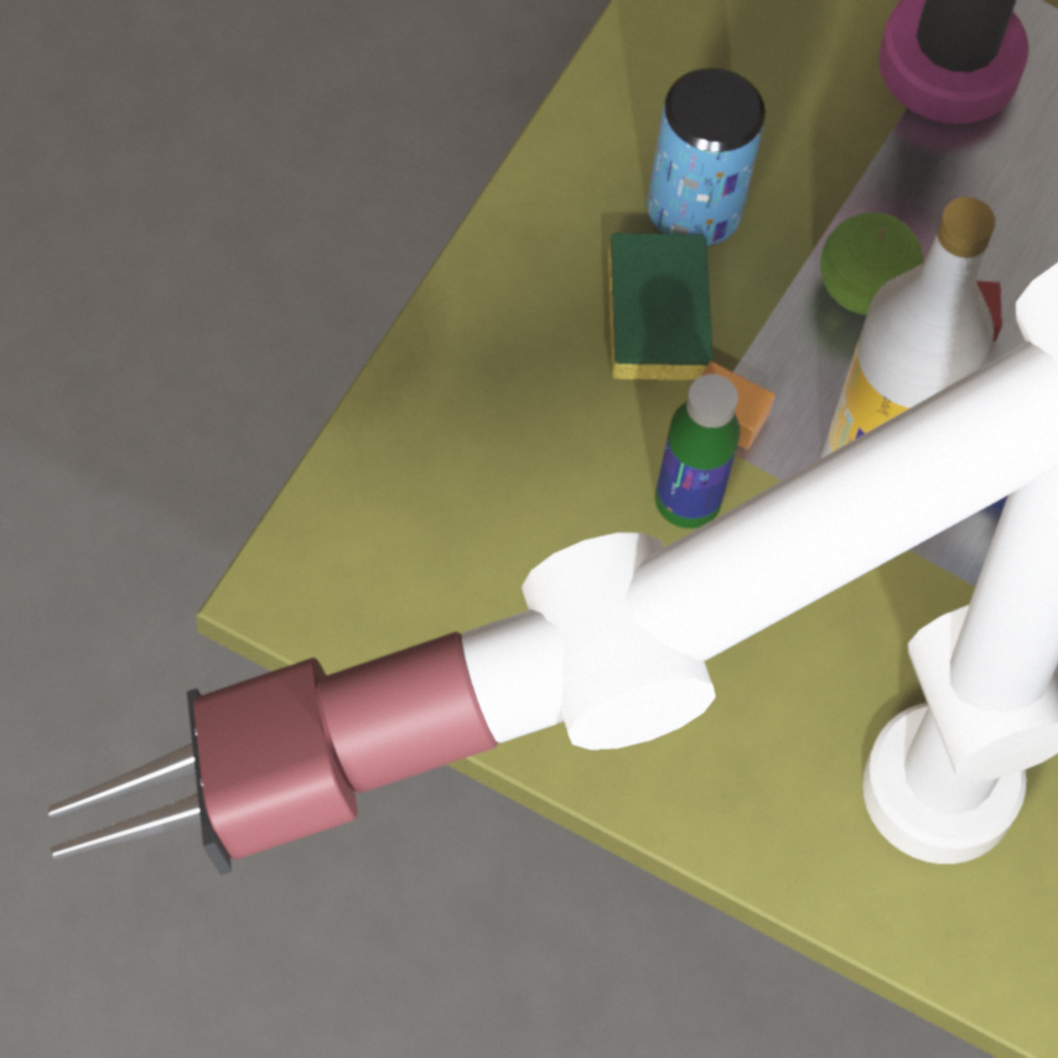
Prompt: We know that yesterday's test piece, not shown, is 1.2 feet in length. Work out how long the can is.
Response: 0.4 feet

